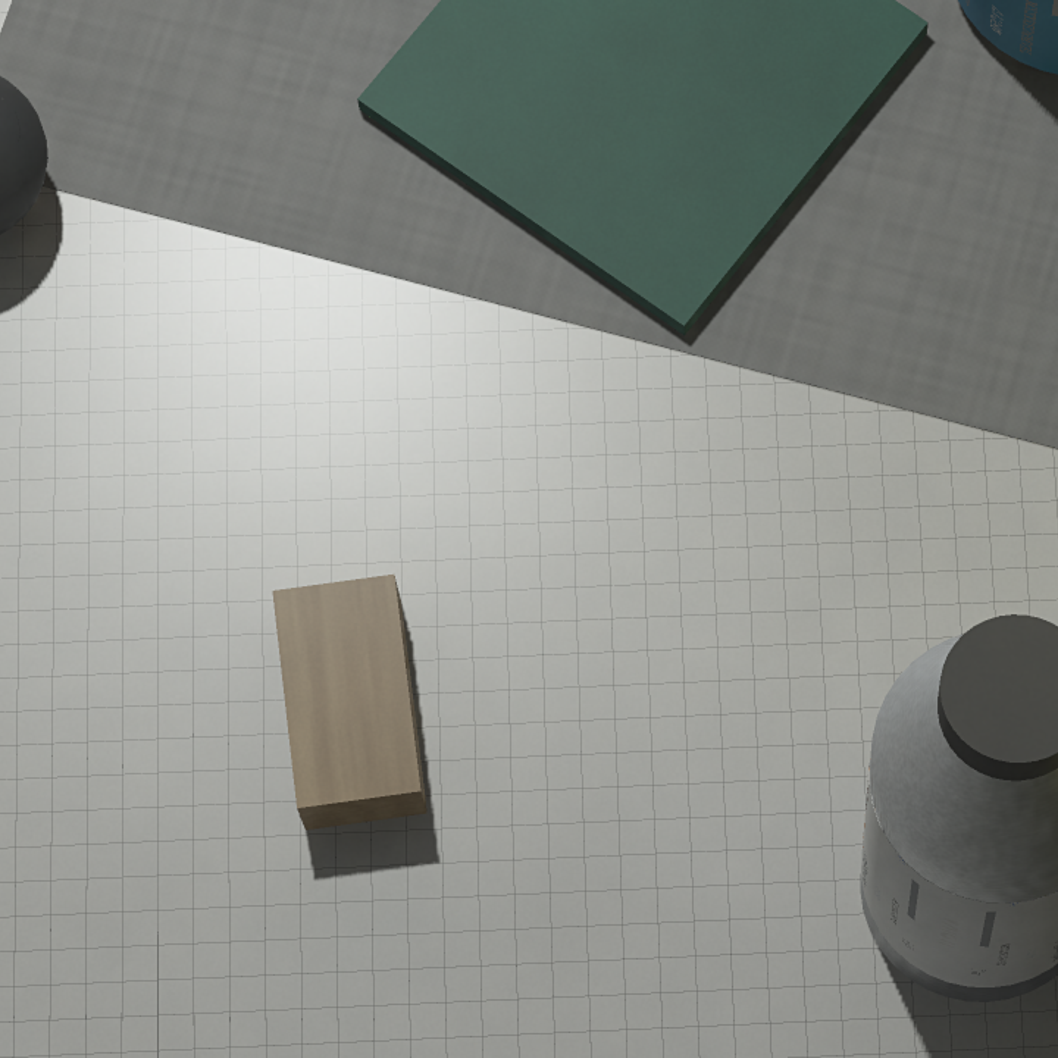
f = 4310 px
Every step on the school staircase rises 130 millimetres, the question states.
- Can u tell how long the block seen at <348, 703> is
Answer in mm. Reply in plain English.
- Somewhere around 55 millimetres.
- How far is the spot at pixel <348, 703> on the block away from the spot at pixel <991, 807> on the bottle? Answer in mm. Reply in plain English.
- Around 185 millimetres.
